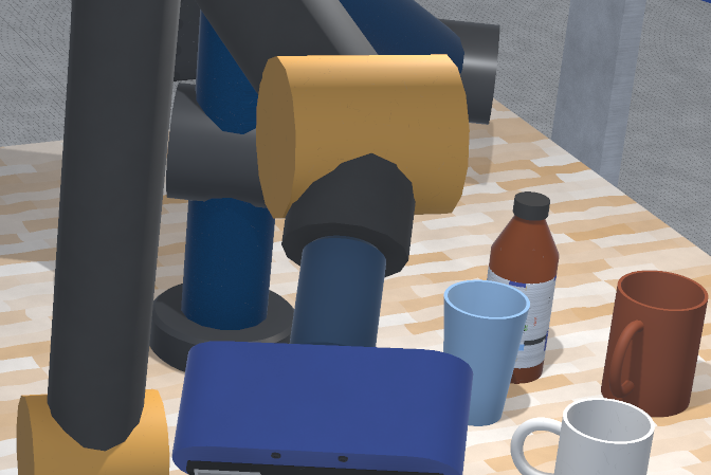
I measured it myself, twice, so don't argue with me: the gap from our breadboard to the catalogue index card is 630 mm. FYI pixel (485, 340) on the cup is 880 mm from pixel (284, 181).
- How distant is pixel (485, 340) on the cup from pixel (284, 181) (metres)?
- 0.88 m
